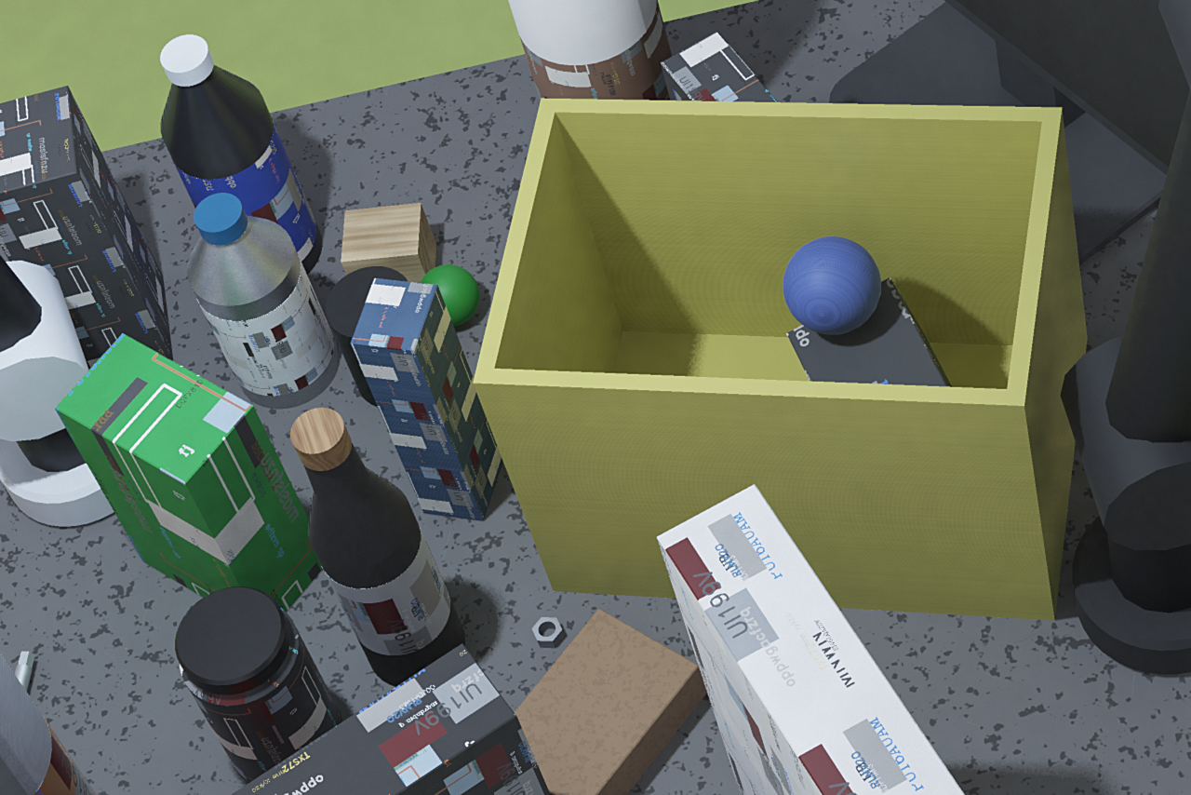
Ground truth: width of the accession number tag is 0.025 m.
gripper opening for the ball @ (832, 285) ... 0.06 m.
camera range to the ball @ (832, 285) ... 1.82 m.
